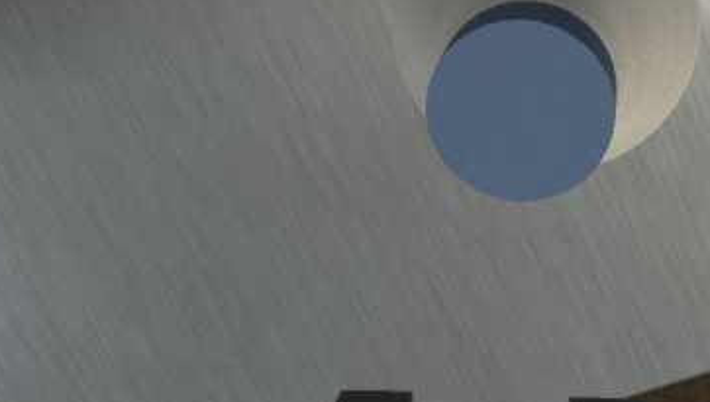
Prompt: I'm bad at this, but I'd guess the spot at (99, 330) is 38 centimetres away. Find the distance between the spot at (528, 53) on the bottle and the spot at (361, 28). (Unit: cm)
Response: 19.4 centimetres.

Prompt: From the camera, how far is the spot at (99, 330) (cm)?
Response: 43.8 centimetres.

